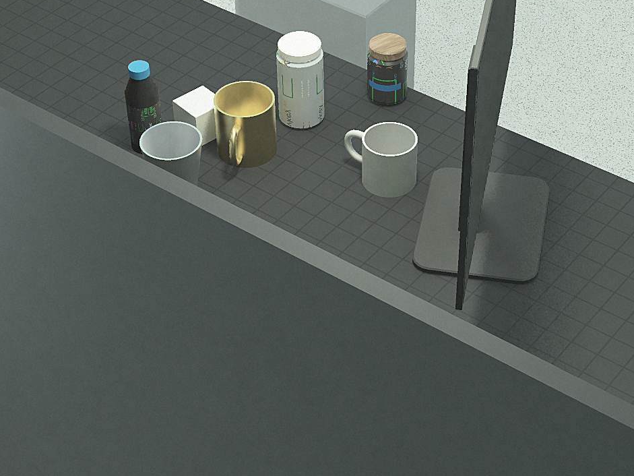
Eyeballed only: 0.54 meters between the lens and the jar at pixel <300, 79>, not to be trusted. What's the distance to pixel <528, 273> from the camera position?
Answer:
Approx. 1.95 meters
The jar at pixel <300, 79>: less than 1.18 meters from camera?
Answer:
No
